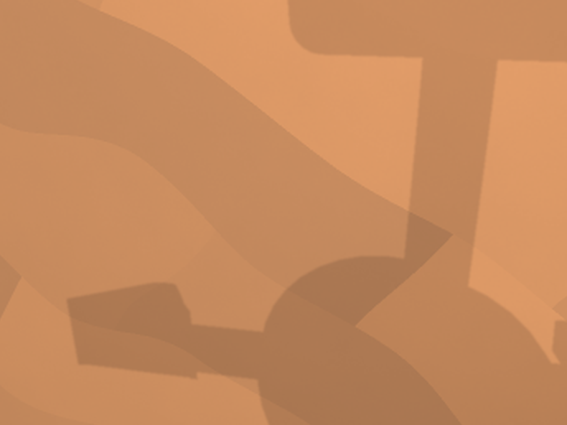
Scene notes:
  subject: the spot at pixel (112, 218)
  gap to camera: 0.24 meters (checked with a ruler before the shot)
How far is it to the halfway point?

It works out to 0.12 meters.

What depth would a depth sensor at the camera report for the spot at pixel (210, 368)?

0.252 meters.

